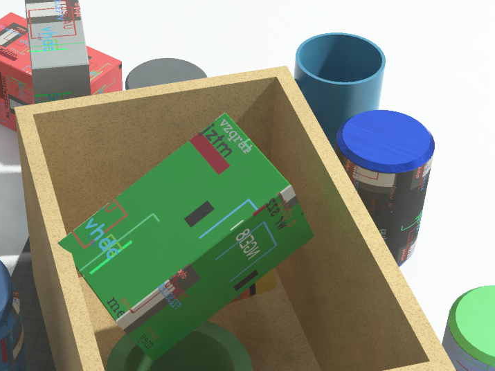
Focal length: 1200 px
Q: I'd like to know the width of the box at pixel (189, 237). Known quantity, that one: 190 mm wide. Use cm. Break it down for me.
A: Physical size = 19.0 cm, as given
So the width is 19.0 cm.
